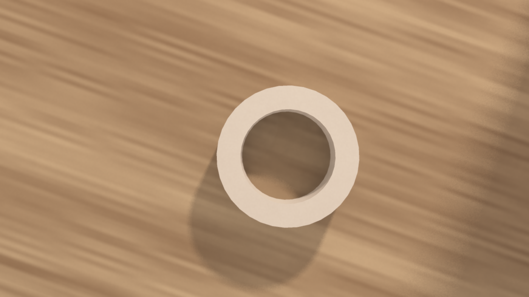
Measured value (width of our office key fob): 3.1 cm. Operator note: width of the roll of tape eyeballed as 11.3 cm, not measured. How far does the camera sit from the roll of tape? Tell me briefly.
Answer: I'd say 25 cm.
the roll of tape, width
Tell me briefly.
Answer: Looks like 4.8 cm.
